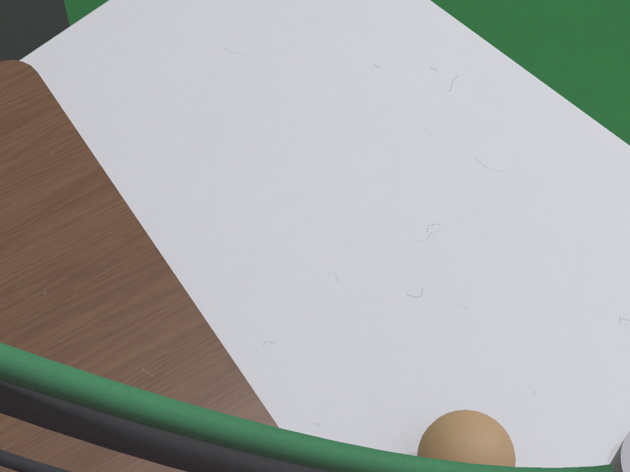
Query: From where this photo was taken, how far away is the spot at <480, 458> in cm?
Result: Maybe 48.2 centimetres.
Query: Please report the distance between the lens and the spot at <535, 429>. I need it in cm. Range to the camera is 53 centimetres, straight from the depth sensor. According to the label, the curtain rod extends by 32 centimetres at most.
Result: The depth is 53 centimetres.
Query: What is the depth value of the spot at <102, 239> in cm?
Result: It's 57.6 centimetres away.
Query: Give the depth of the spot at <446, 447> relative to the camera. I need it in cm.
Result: The depth is 48.5 centimetres.
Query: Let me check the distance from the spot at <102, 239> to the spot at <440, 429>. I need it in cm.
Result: 18.7 centimetres
